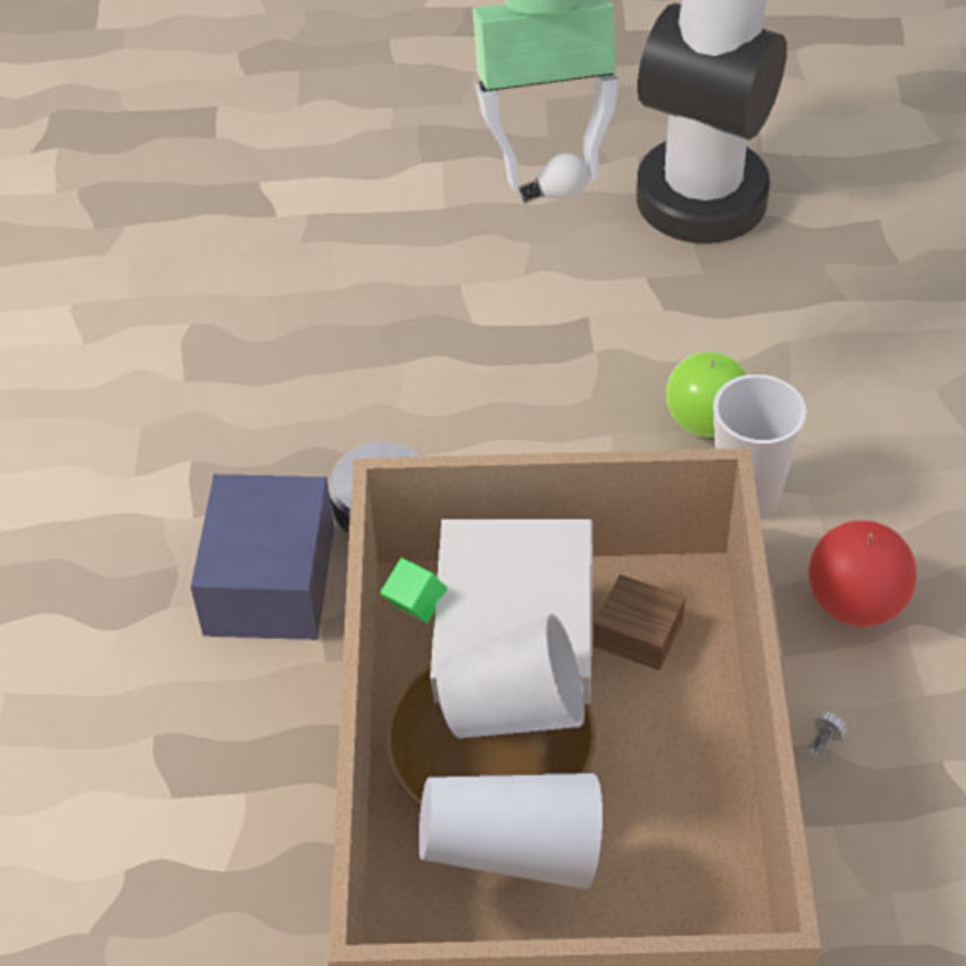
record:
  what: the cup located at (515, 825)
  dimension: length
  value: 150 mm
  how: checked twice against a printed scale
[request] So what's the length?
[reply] 150 mm
